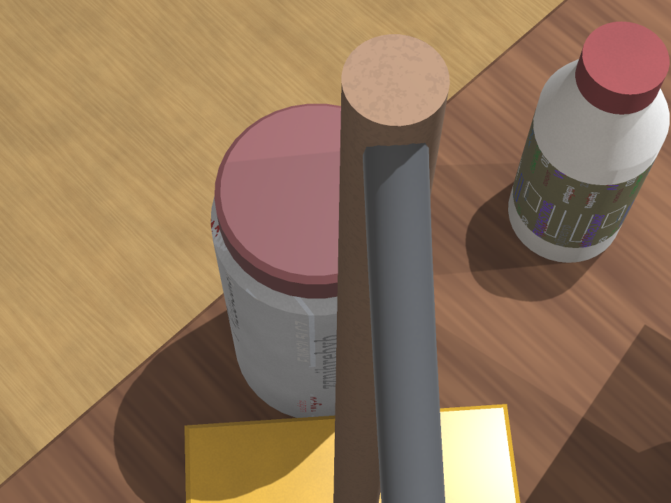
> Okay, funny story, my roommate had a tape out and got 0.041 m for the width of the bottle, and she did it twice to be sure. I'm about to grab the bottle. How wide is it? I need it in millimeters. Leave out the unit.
41
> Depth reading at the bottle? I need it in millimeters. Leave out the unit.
371
